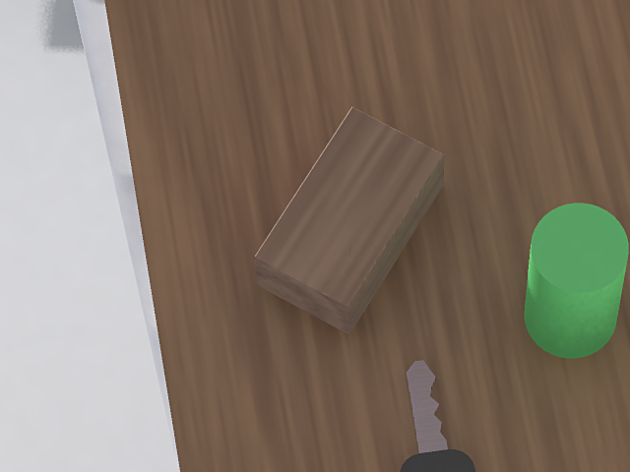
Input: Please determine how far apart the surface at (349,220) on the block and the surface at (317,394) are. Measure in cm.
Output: Looks like 5.1 centimeters.
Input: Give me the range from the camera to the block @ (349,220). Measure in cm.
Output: About 84.3 centimeters.
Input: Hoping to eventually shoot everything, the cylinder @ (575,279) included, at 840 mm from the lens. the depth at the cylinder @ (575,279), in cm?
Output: The camera is 80.4 centimeters from the cylinder @ (575,279).
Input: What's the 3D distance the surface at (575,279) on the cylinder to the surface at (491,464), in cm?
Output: Close to 6.6 centimeters.
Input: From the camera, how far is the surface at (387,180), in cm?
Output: That's 84.8 centimeters.
